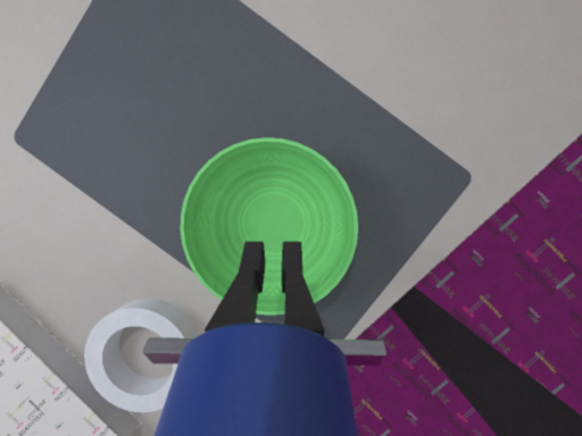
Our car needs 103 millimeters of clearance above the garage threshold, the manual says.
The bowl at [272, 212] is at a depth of 251 millimeters.
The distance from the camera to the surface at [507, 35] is 233 millimeters.
